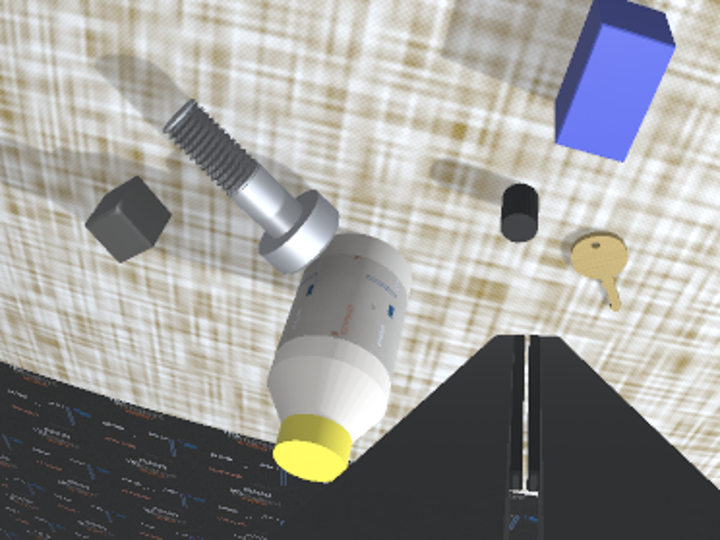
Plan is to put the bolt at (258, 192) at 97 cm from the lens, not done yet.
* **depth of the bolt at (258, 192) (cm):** 31
